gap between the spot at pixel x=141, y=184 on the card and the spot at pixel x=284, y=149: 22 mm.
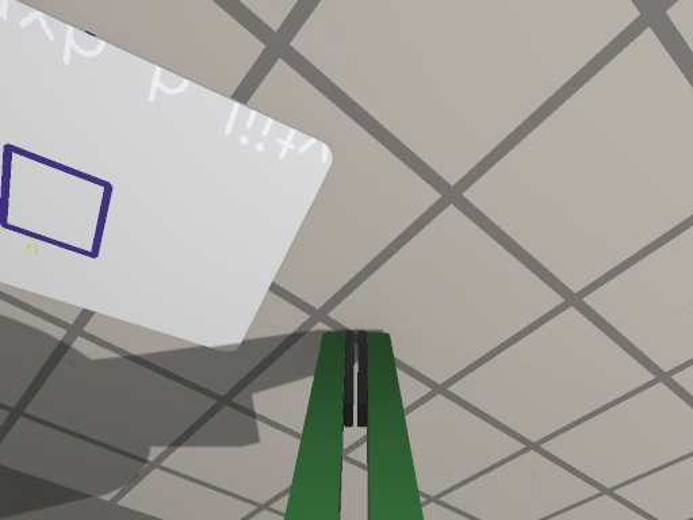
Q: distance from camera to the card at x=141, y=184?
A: 68 mm
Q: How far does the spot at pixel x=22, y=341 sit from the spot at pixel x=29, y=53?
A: 56 mm
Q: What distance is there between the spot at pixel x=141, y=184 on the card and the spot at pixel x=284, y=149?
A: 22 mm
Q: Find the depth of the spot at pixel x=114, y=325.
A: 85 mm
